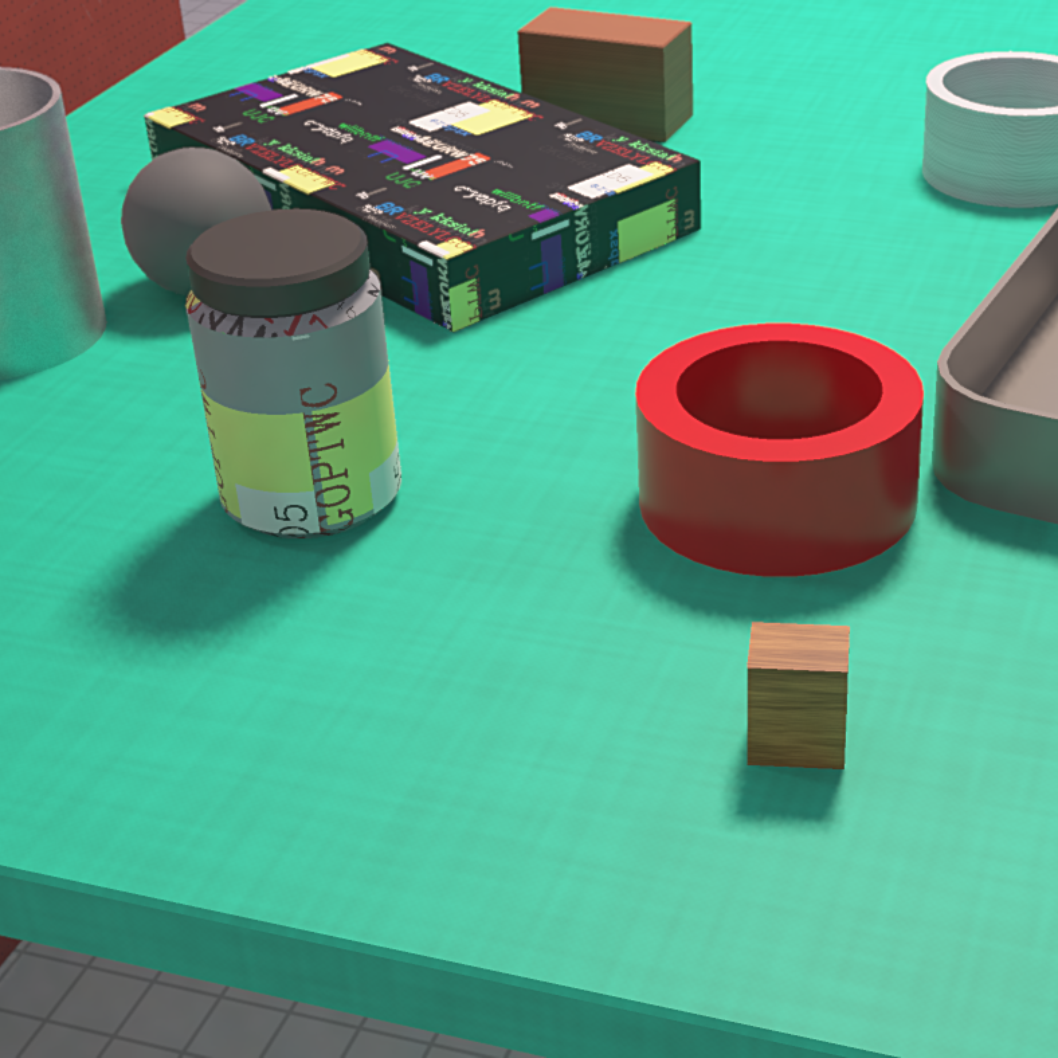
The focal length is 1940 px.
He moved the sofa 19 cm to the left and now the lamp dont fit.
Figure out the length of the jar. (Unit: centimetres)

About 11.9 cm, I think.

